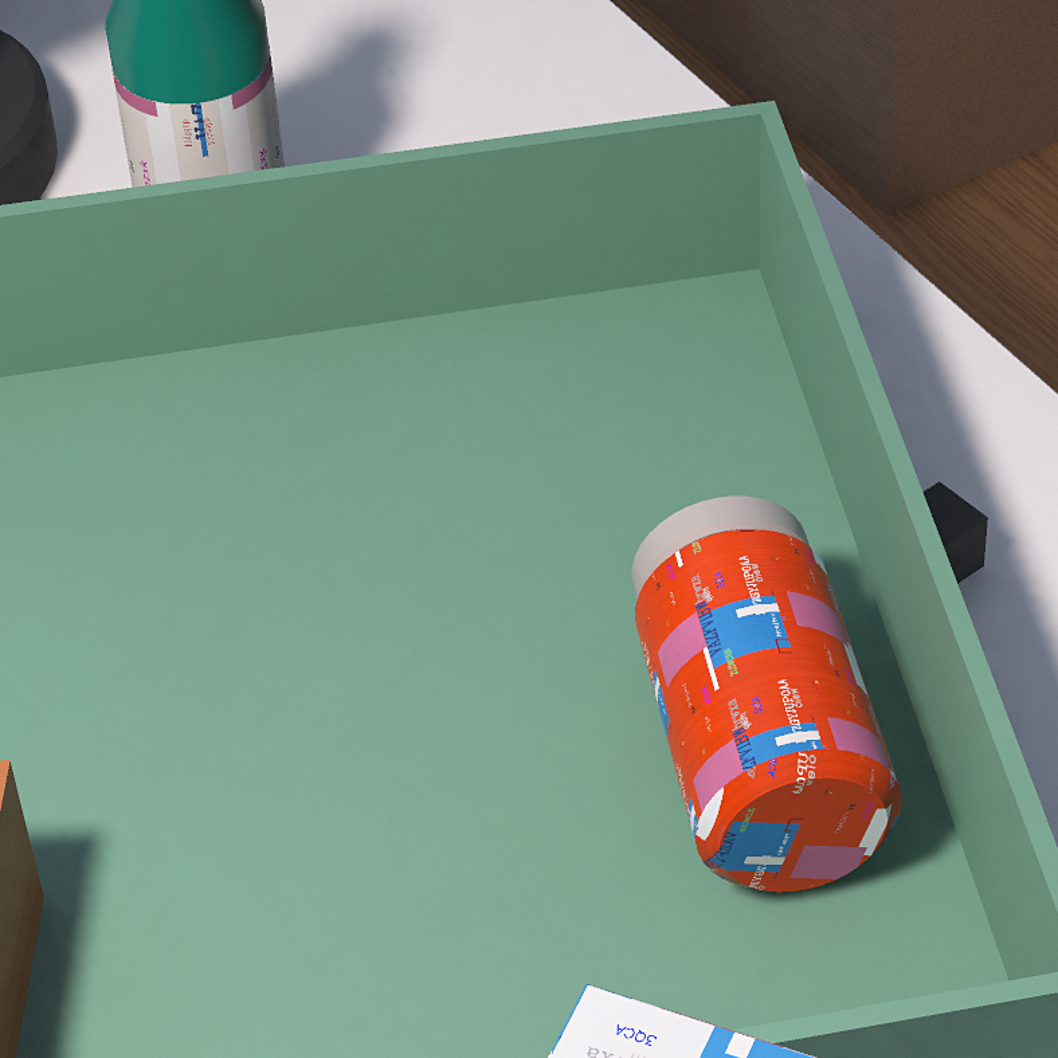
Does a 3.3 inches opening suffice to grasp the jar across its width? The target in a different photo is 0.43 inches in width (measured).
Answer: Yep
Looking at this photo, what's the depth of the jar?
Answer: I'd say 36.3 inches.
